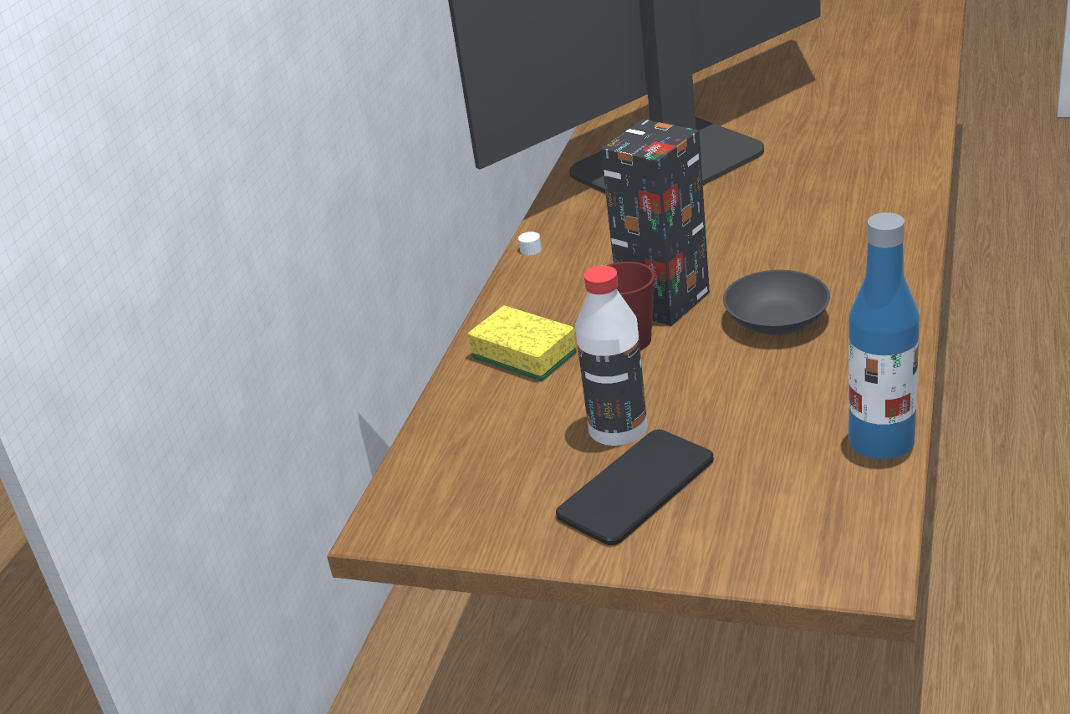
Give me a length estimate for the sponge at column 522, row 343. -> 4.2 inches
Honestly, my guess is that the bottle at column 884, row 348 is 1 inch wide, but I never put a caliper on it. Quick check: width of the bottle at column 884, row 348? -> 2.3 inches
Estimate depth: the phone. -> 49.2 inches
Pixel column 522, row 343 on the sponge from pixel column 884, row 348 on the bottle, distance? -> 15.7 inches
